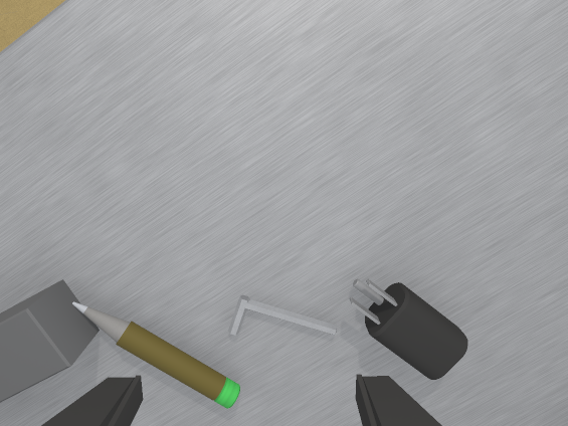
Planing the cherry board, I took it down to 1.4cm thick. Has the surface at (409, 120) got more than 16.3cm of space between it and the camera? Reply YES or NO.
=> YES
